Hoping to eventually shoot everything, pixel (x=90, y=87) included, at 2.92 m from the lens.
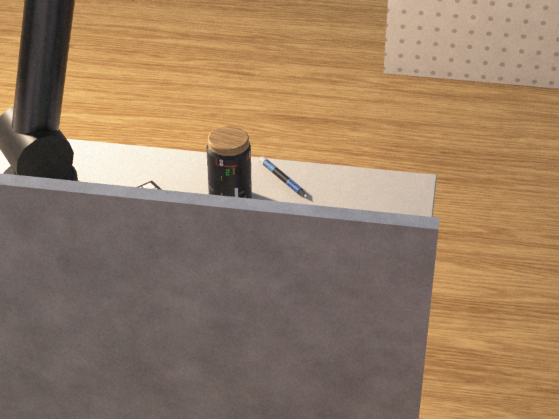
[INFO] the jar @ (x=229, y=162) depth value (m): 2.08
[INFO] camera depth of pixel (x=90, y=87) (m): 3.67
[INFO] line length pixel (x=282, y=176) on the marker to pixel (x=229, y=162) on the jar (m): 0.16
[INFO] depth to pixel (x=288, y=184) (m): 2.2
